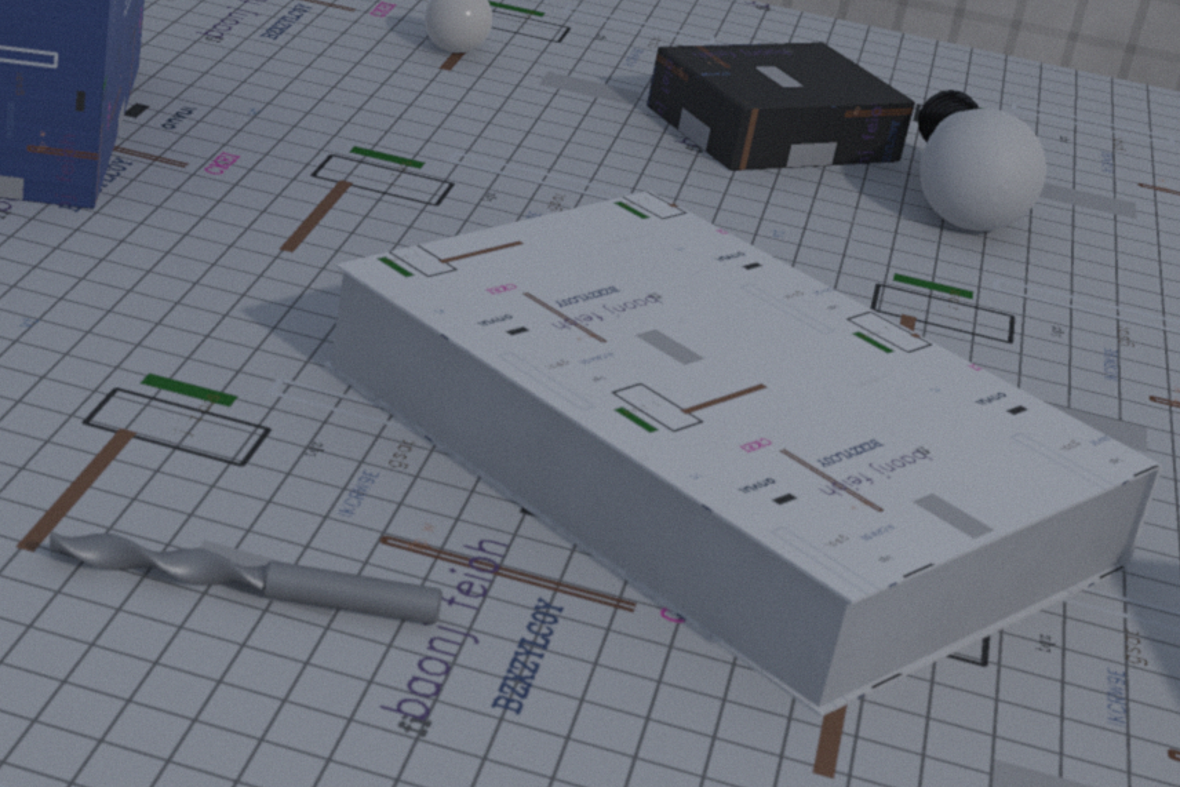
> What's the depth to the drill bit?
55.9 cm.
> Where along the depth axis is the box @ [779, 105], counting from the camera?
86.7 cm.
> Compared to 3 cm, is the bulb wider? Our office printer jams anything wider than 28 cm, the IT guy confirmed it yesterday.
Yes.
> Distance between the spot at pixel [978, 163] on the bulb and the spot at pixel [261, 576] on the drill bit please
38.9 cm.
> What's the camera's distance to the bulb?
82.1 cm.
